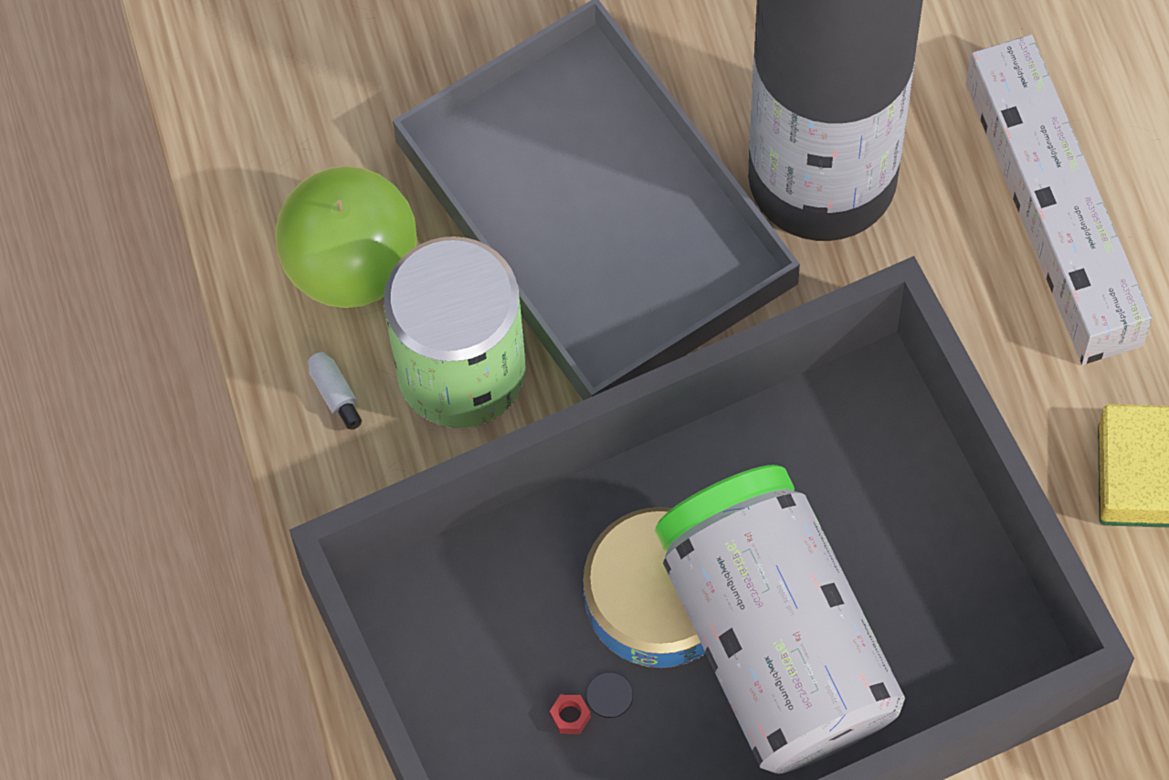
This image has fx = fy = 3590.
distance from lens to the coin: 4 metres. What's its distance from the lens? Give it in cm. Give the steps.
Distance from the camera = 400.0 cm (from the question)
No estimate is needed, so the answer is 400.0 cm.
